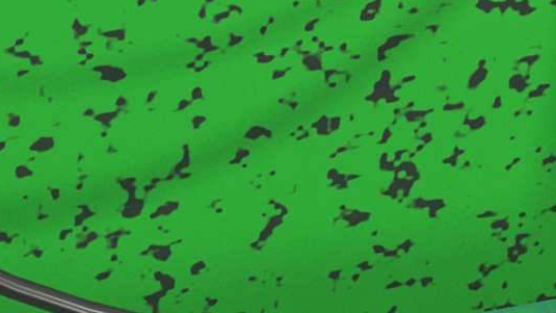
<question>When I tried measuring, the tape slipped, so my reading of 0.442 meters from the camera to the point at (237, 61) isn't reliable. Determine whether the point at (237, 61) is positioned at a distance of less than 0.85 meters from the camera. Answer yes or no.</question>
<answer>No</answer>
